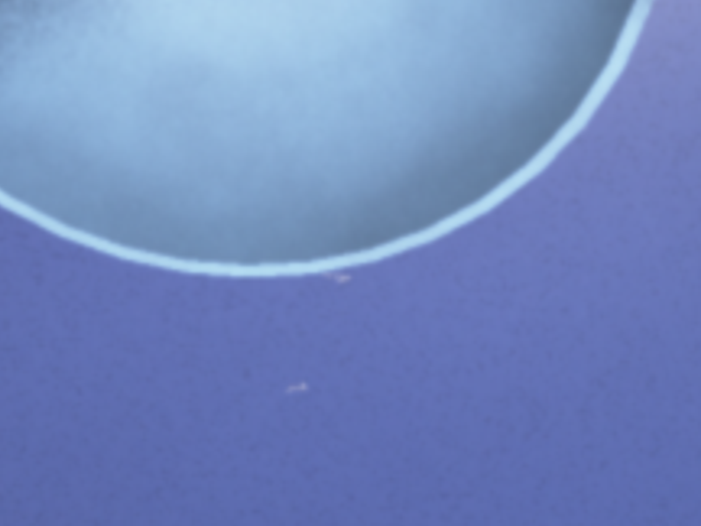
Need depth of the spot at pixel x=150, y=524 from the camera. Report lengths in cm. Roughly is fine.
40 centimeters
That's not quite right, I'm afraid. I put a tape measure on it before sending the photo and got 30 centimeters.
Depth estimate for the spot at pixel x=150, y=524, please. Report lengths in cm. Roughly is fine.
30 centimeters
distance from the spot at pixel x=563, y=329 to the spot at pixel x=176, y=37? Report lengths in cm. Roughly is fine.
11 centimeters
